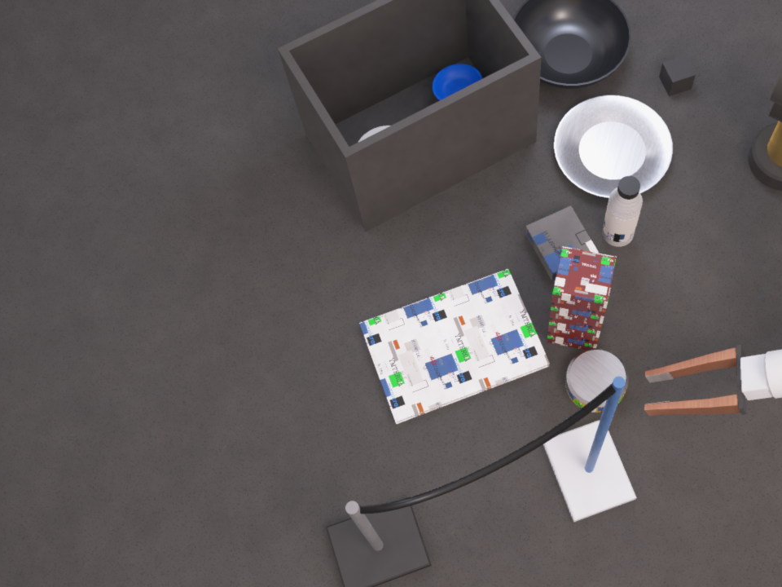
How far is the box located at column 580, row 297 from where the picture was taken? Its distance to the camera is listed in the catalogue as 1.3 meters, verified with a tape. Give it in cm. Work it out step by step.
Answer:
Depth ≈ 130.0 cm (as stated)
No estimate is needed, so the answer is 130.0 cm.
